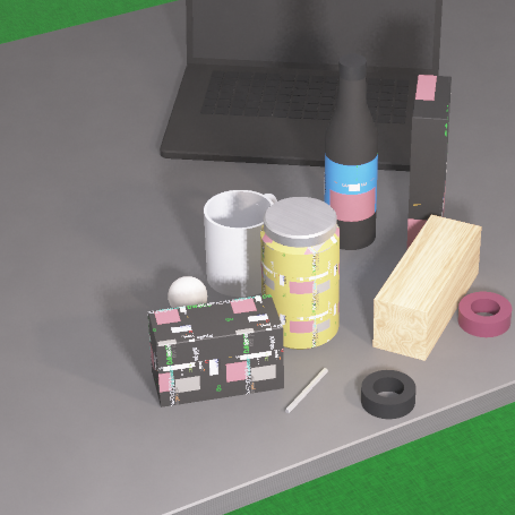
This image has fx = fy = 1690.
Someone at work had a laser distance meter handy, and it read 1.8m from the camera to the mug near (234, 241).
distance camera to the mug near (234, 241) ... 1.8m
